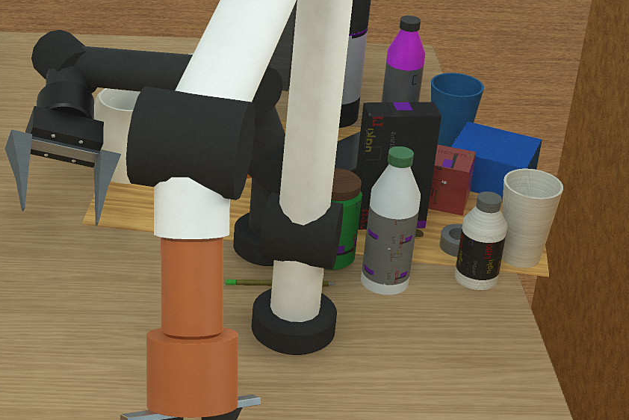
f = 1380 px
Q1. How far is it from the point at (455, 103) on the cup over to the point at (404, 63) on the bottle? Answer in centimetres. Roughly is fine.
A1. About 10 cm apart.

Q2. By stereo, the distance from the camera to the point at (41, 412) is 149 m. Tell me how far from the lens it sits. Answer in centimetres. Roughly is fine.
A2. 149 m can't be right. It looks like about 149 cm.

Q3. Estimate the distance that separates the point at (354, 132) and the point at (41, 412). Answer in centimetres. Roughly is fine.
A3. Approximately 77 cm.

